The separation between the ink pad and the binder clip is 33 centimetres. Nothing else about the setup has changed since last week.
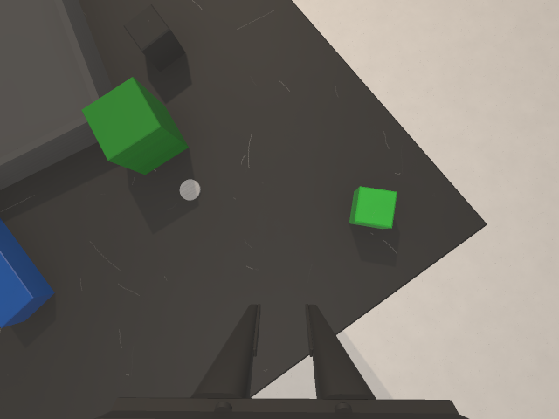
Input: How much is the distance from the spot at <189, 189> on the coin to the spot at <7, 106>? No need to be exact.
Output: 23 centimetres
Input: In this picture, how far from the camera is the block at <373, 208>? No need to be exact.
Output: 21 centimetres
